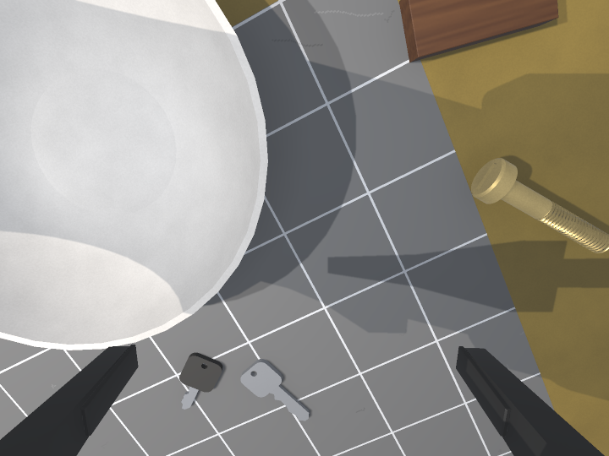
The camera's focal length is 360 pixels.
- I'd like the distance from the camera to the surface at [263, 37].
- About 17.6 centimeters.
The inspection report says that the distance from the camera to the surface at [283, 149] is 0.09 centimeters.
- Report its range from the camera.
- I think there's been a mix-up: it looks like 19 centimeters, not 0.09 centimeters.
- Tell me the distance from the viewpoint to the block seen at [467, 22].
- About 16.2 centimeters.
